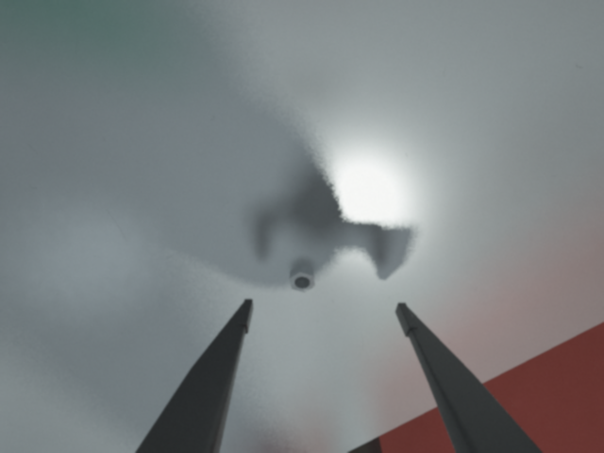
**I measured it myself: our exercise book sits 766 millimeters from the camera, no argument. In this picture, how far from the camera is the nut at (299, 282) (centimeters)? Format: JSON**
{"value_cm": 16.4}

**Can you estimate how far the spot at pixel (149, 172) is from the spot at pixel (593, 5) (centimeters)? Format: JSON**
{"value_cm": 21.2}

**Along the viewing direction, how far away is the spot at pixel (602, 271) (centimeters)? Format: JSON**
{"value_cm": 15.7}

